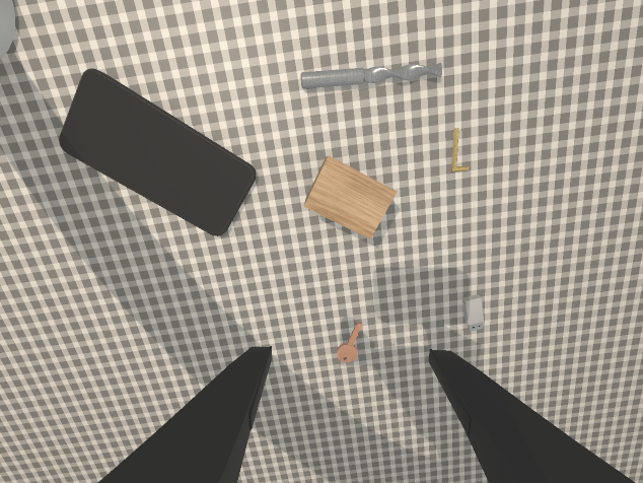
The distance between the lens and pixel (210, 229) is 25.1 centimeters.
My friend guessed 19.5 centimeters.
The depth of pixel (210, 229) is 25.1 centimeters.
